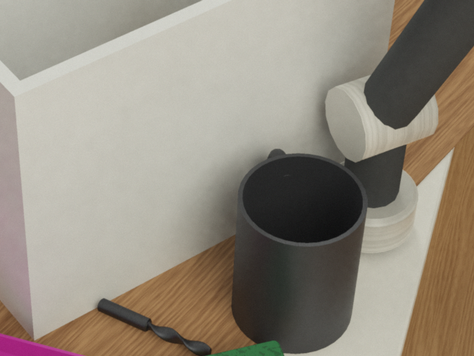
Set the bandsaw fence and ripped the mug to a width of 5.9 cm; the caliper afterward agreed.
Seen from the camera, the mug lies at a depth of 72.3 cm.
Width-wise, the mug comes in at 5.9 cm.
